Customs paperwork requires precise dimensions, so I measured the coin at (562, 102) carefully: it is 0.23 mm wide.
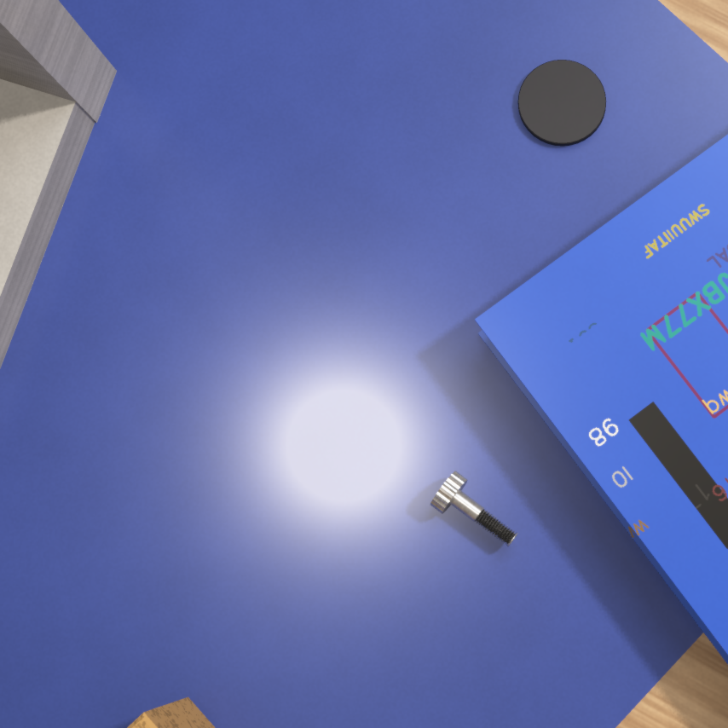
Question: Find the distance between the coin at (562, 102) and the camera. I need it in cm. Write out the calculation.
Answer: 0.23 mm can't be right, so I'll go by the picture.
Actual size: about 2.1 cm
Opposite edges: (518, 102), (605, 102)
Size in pixels = 605 - 518 = 87 px
Focal length: about 1330 px
Distance = focal length * actual size / size in pixels = 1330 * 2.1 / 87 = 32.1 cm
